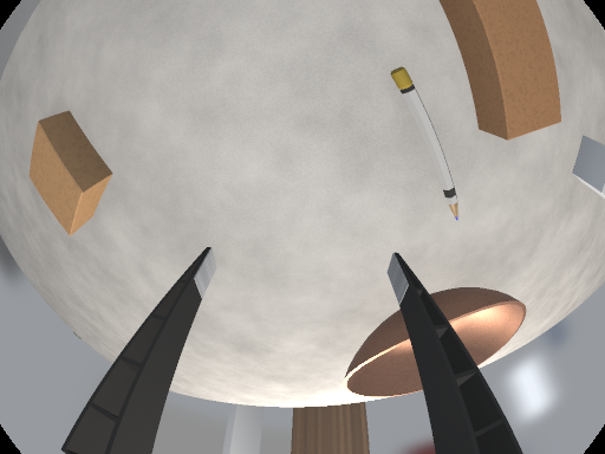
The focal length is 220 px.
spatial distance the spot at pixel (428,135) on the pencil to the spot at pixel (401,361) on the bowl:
20.6cm.
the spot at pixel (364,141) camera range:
9.2cm.
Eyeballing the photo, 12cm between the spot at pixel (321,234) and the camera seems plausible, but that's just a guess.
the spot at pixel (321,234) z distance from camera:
11.9cm.
